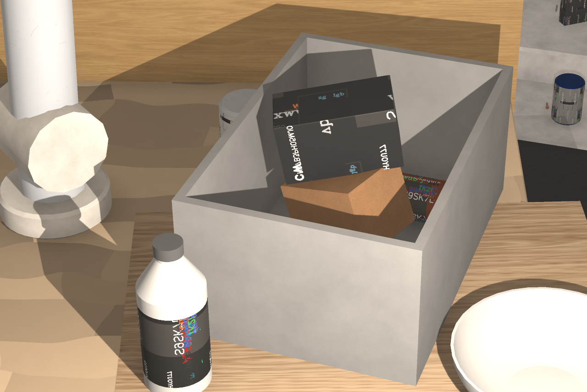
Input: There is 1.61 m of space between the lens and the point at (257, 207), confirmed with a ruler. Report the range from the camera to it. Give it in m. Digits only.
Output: 1.61
